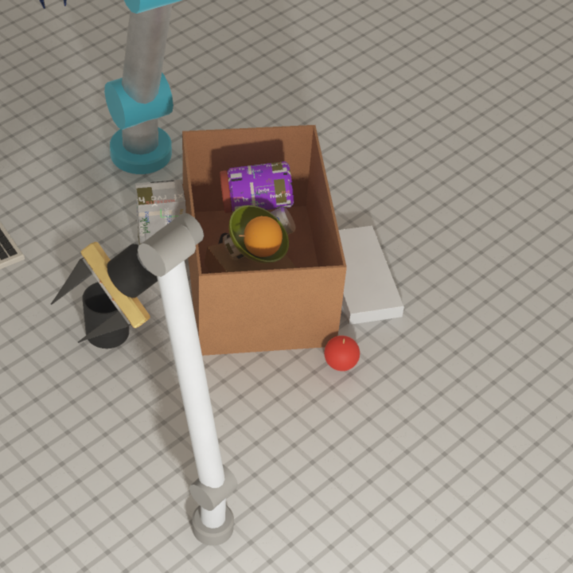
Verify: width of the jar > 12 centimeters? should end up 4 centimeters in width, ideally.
no
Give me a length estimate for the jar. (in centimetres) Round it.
13
